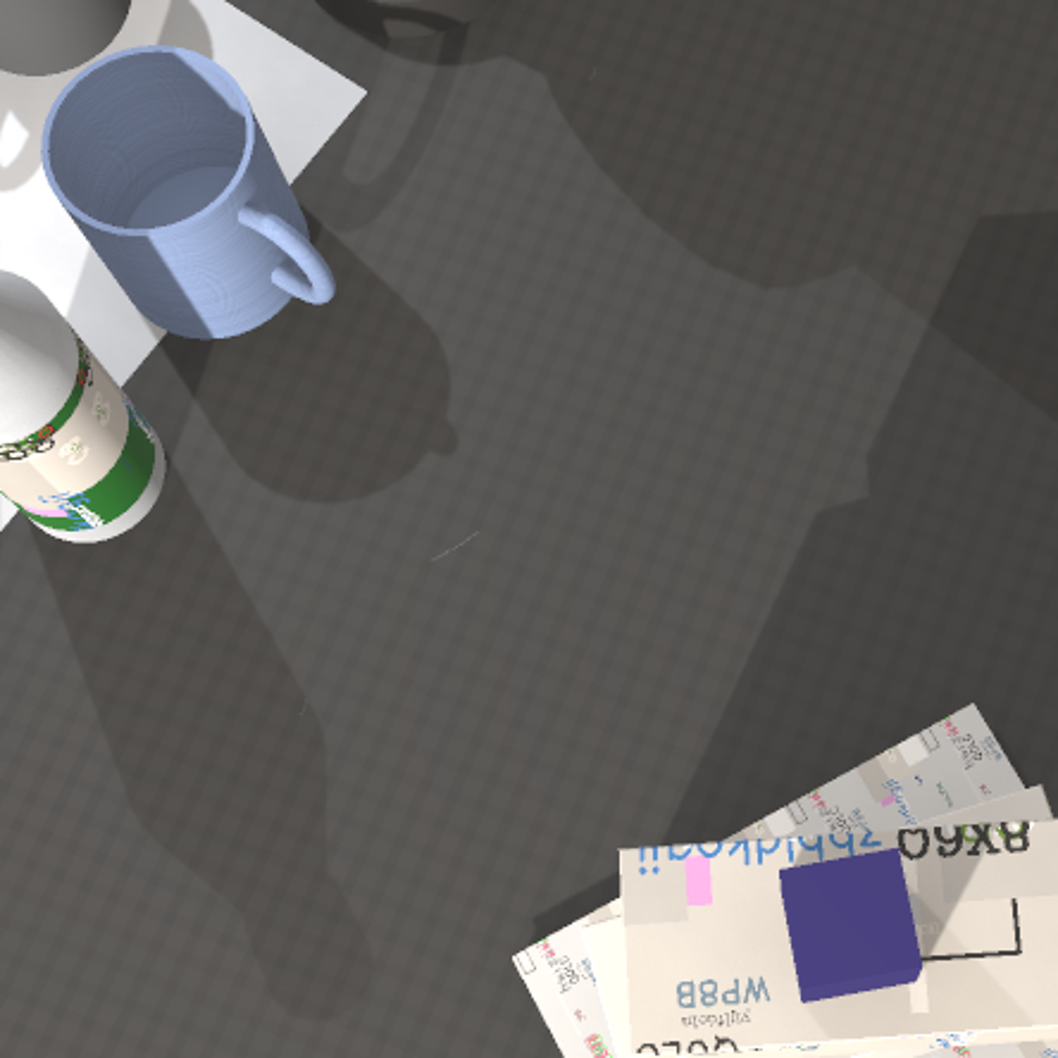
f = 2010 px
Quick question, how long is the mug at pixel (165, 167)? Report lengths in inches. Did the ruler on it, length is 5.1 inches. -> 5.1 inches
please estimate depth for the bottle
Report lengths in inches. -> 30.8 inches
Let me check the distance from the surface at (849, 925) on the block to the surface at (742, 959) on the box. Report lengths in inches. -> 2.2 inches
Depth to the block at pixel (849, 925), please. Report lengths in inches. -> 26.4 inches
